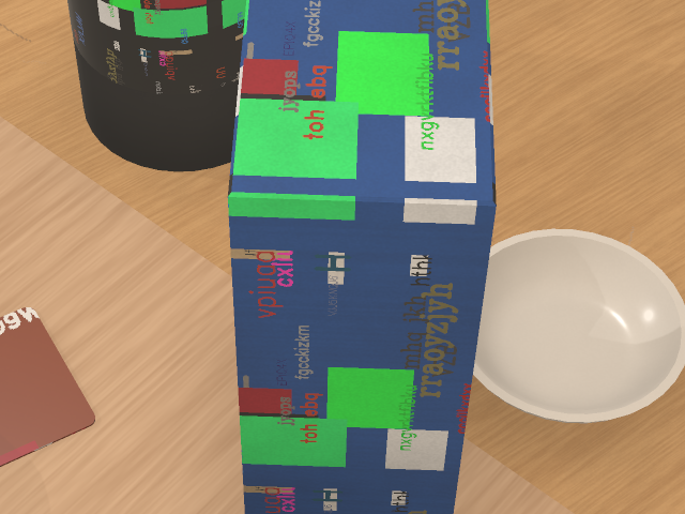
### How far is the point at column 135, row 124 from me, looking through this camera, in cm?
about 58.7 centimetres

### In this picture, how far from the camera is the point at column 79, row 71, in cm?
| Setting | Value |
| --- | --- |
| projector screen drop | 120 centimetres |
about 59.7 centimetres

